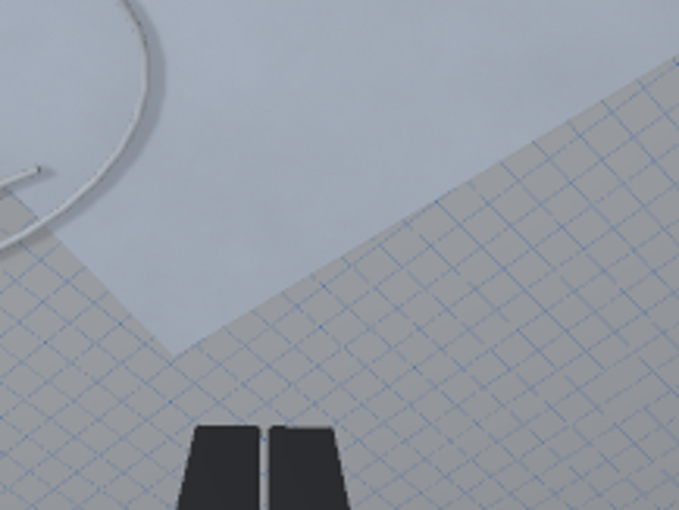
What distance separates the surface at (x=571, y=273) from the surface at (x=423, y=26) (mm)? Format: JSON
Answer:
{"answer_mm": 112}
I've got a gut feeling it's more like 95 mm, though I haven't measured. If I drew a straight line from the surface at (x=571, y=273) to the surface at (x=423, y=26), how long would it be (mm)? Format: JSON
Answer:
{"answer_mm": 112}
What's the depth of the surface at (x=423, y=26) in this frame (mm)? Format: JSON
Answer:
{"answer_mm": 360}
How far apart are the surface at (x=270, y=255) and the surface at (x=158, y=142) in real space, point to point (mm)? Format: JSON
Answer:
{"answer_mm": 58}
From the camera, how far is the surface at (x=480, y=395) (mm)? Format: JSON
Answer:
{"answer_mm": 447}
